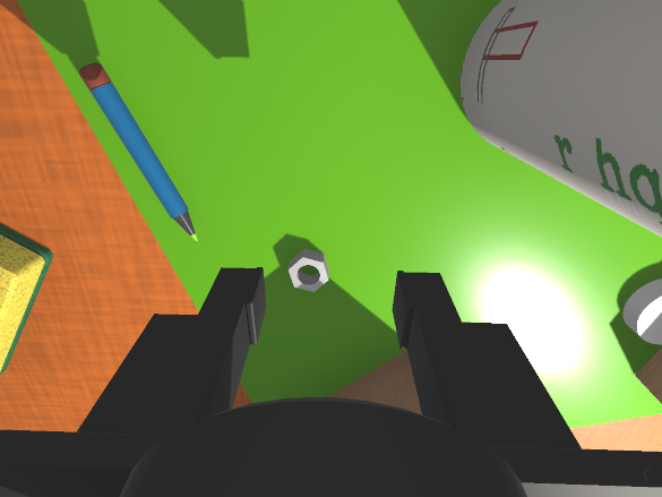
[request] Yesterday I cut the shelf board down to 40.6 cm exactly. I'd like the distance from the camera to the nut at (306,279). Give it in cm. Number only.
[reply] 20.3
